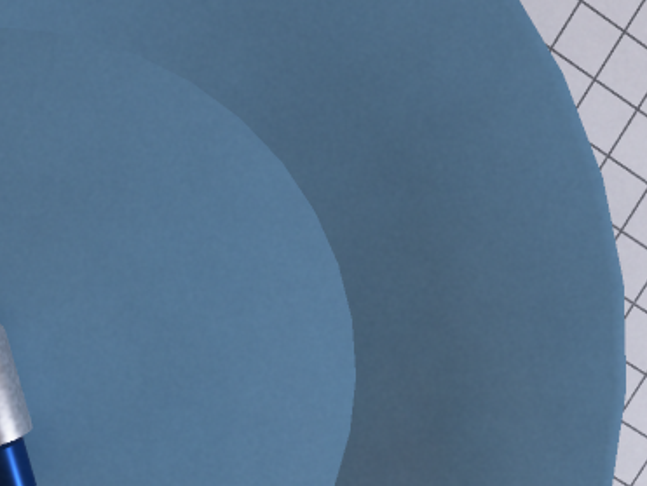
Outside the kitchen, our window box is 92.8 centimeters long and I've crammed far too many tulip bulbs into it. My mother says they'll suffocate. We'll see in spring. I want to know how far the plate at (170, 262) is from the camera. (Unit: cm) 16.1 cm
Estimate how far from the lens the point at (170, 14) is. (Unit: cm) 15.8 cm
